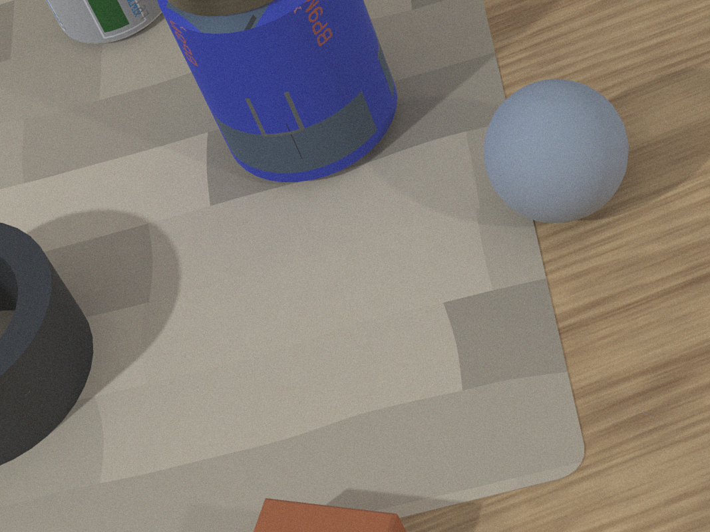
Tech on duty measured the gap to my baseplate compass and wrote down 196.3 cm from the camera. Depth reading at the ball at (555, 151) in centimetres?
Approximately 74.6 cm
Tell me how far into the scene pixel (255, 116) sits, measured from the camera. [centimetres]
Approximately 81.2 cm
